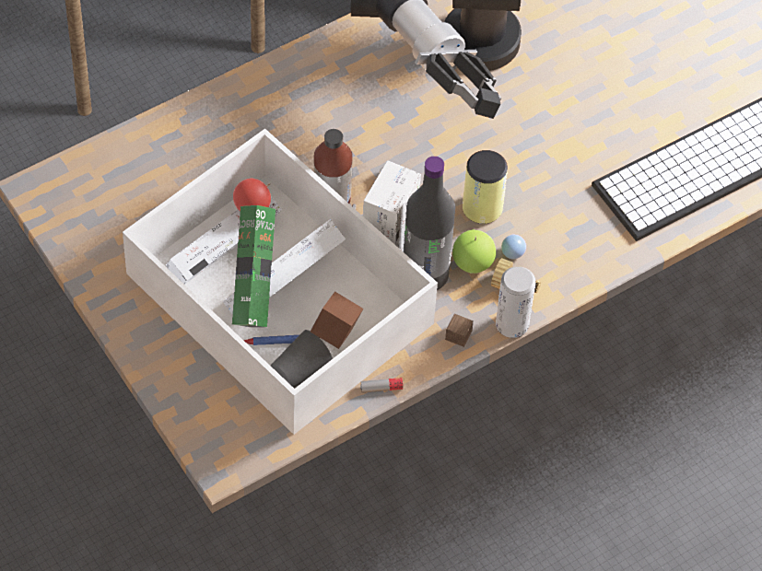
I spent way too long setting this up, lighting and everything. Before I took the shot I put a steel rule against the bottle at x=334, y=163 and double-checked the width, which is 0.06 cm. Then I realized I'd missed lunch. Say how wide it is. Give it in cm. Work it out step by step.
0.06 cm can't be right, so I'll go by the picture.
Depth ≈ 401.7 cm
Edges: (313, 165), (351, 166)
Size in pixels = √((351 - 313)² + (166 - 165)²) = 38 px
Focal length ≈ 2510 px
Real size = depth × size in pixels / focal length = 401.7 × 38 / 2510 = 6.1 cm
